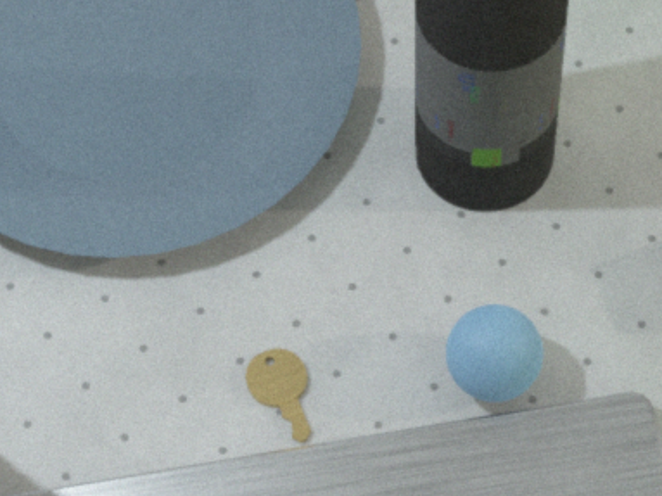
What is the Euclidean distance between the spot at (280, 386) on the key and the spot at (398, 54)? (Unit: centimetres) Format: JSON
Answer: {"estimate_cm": 16.8}
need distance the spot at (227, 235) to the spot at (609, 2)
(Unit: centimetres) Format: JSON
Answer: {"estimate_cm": 20.3}
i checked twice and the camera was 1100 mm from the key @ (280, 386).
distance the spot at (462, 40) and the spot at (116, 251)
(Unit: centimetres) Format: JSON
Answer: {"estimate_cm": 18.5}
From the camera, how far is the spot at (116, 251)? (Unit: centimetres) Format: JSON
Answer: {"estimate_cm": 111.3}
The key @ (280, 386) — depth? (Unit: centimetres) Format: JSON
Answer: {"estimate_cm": 110}
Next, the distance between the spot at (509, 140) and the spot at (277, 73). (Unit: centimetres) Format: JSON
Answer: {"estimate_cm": 12.8}
